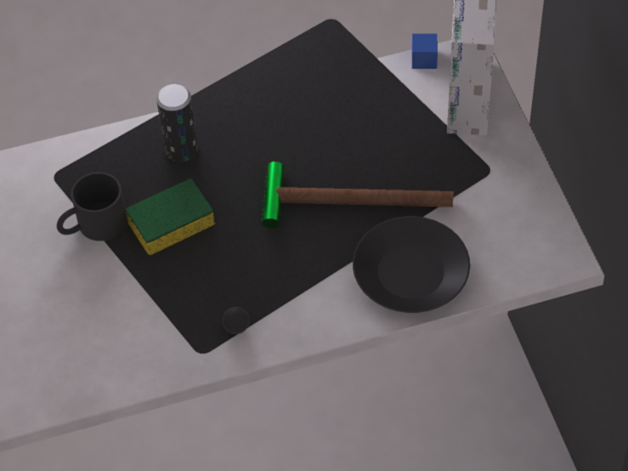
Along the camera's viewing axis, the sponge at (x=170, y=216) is 8.2 ft out.
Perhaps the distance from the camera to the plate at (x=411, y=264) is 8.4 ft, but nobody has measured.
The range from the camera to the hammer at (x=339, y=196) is 8.3 ft.
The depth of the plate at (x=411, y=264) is 8.1 ft.
